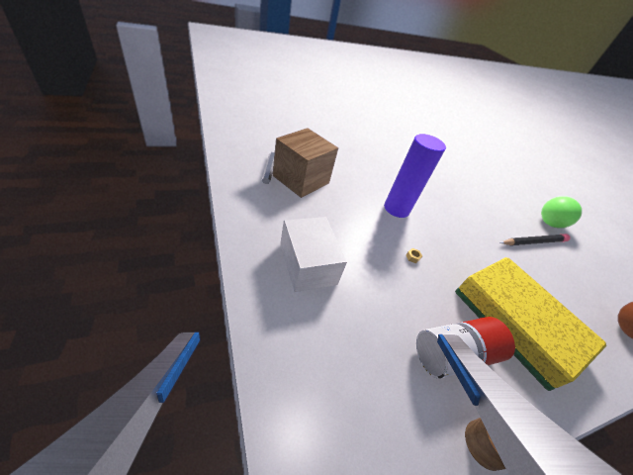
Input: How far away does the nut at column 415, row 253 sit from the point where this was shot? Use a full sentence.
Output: The range from the camera to the nut at column 415, row 253 is 0.298 m.
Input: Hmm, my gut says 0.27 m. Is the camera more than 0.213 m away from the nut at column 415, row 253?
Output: Yep
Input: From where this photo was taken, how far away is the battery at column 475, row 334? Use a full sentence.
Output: The battery at column 475, row 334 sits 0.21 m from the camera.
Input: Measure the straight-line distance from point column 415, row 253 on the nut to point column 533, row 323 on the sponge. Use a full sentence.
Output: Point column 415, row 253 on the nut and point column 533, row 323 on the sponge are 0.109 m apart.
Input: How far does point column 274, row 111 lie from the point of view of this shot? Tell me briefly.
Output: The depth of point column 274, row 111 is 0.46 m.
